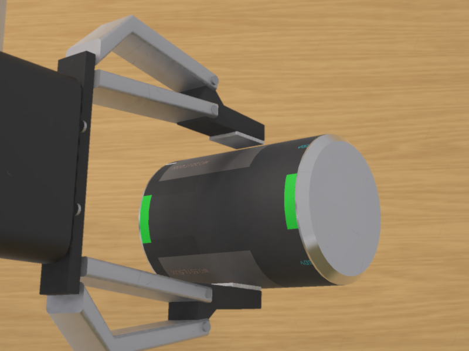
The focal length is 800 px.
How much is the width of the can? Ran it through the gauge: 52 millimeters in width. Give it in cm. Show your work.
Actual size ≈ 5.2 cm (your figure)
There's nothing to calculate: the width is 5.2 cm.
